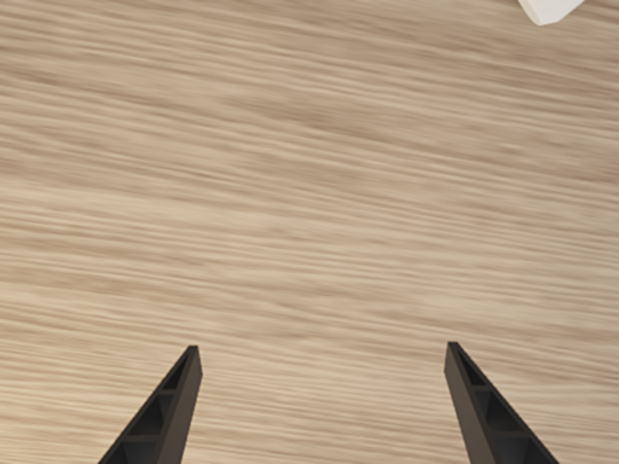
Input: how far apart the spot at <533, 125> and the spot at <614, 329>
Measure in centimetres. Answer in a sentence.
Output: The vector from the spot at <533, 125> to the spot at <614, 329> has a length of 14.5 cm.
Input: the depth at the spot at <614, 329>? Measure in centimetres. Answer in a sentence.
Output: The range from the camera to the spot at <614, 329> is 30.3 cm.
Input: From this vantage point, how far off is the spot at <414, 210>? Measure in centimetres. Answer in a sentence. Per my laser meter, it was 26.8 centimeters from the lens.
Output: The camera is separated from the spot at <414, 210> by 26.8 cm.
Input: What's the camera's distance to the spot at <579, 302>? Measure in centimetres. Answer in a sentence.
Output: Seen from the camera, the spot at <579, 302> lies at a depth of 29.5 cm.
